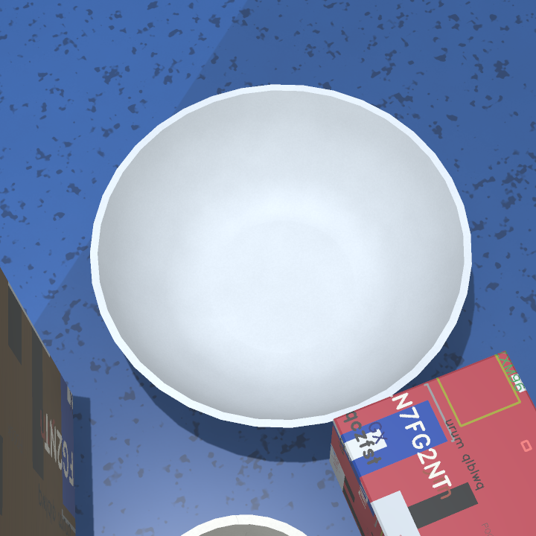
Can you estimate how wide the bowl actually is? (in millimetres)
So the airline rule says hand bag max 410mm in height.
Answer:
150mm, roughly.
